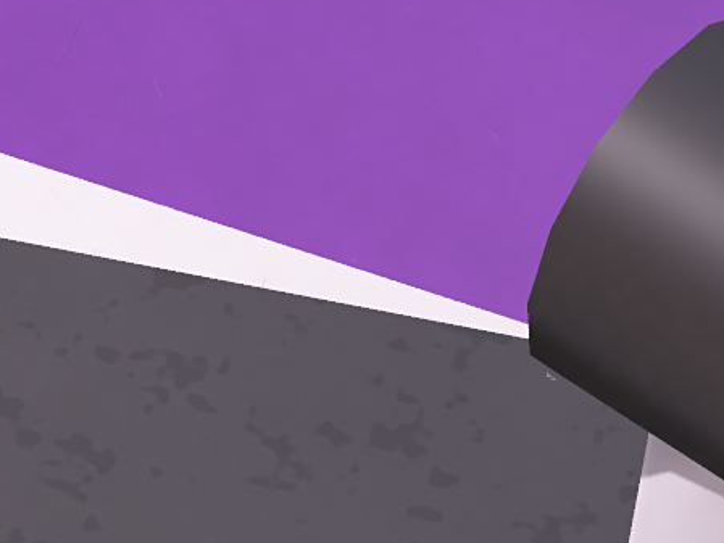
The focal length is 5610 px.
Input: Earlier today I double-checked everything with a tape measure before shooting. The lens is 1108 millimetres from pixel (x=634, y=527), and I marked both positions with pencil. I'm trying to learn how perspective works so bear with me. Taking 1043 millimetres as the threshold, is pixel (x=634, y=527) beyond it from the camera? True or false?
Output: true
